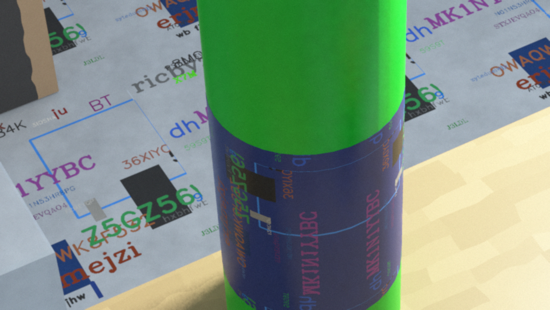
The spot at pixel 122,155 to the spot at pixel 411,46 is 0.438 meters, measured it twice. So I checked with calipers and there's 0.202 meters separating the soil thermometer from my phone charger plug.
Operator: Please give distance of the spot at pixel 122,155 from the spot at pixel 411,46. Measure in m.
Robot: 0.438
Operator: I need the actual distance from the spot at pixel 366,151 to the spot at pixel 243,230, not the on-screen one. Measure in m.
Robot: 0.077
